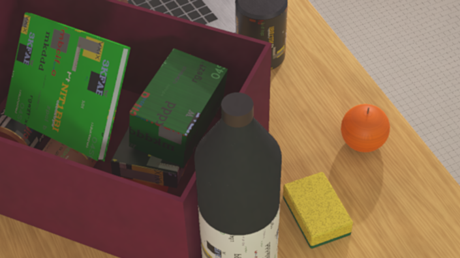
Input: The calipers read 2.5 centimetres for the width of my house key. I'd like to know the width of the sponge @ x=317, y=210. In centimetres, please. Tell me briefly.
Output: 6.2 centimetres, roughly.
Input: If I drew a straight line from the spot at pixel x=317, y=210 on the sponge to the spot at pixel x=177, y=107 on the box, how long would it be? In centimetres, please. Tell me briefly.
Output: Somewhere around 21.9 centimetres.
